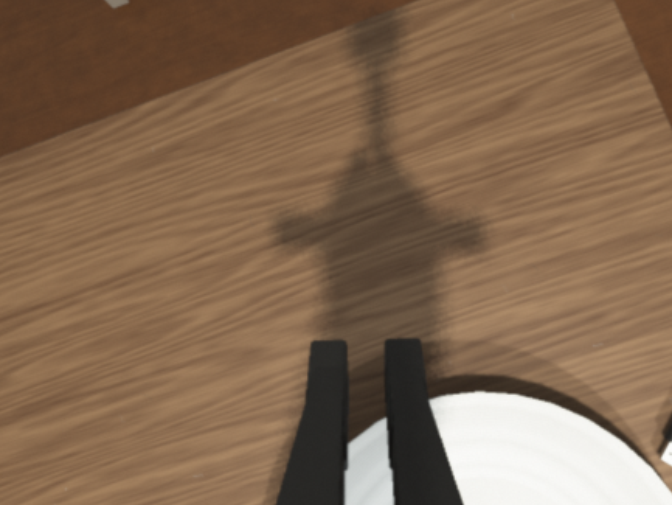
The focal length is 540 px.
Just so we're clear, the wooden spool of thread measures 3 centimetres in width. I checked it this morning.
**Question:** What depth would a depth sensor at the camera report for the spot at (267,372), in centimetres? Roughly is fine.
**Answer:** 38 centimetres

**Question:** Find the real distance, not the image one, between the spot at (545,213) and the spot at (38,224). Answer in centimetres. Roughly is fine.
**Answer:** 37 centimetres

